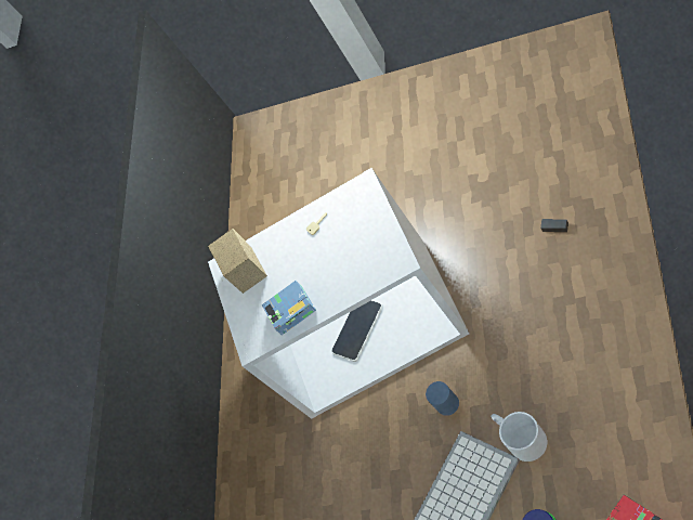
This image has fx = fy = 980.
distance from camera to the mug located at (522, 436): 189 centimeters.
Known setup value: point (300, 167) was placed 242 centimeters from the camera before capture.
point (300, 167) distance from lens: 242 centimeters.
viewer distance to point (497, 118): 225 centimeters.
